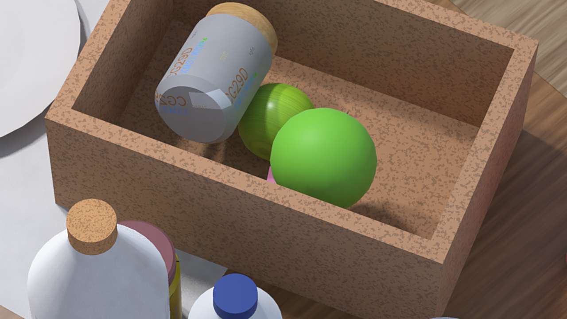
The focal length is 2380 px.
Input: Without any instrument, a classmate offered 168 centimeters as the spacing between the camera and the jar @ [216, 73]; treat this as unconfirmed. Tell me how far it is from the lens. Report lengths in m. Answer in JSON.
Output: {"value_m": 1.71}
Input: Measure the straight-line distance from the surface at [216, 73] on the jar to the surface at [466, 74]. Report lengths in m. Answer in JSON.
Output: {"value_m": 0.19}
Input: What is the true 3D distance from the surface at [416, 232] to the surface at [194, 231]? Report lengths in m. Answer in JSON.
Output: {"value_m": 0.17}
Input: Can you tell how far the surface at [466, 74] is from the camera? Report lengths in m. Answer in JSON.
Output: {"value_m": 1.77}
